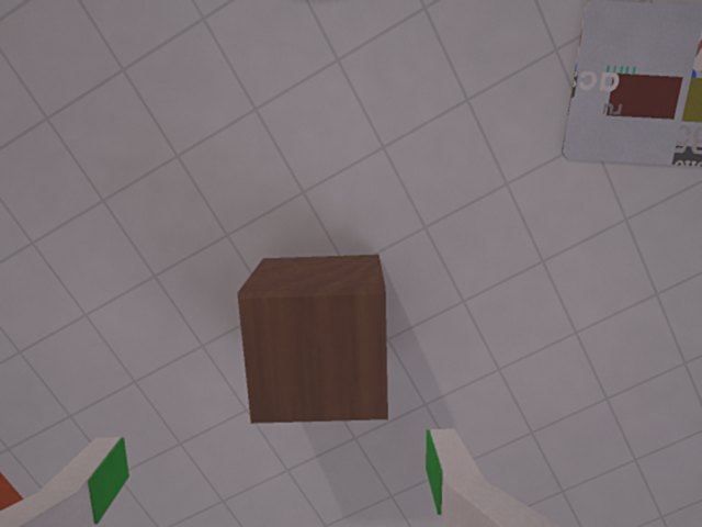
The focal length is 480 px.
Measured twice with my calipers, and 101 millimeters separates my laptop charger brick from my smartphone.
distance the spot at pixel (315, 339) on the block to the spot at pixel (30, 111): 138 millimeters
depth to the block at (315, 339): 151 millimeters
